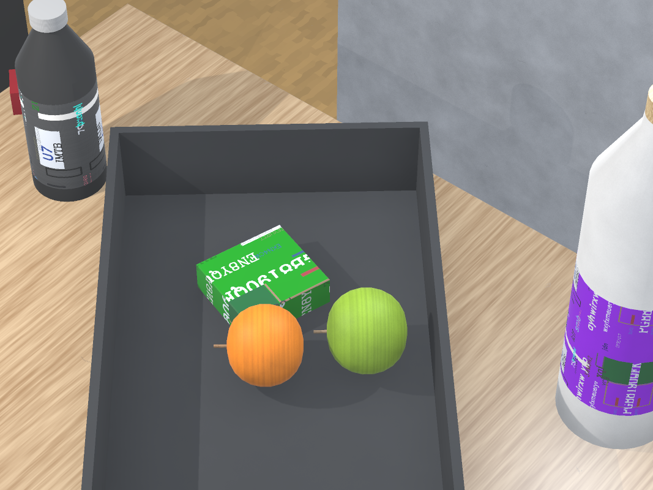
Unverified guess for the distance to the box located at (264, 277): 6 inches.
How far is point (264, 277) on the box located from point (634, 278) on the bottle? 13 inches
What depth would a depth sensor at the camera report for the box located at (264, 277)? 55.4 inches
